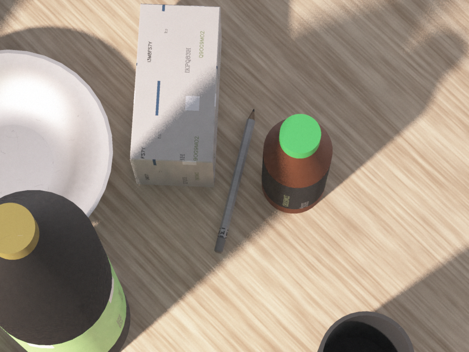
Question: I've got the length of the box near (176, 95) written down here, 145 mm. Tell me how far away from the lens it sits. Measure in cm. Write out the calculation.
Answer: Real size = 14.5 cm, as given
Opposite edges: (171, 185), (180, 5)
Size in pixels = √((180 - 171)² + (185 - 5)²) = 180 px
Focal length ≈ 1300 px
Distance from the camera = focal length × real size / size in pixels = 1300 × 14.5 / 180 = 104.7 cm
